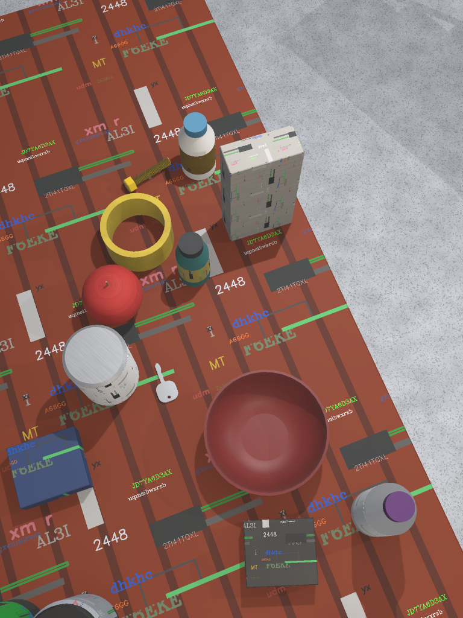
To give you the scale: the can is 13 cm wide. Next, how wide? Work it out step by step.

True span ≈ 13.0 cm (from the question)
There's nothing to calculate: the width is 13.0 cm.
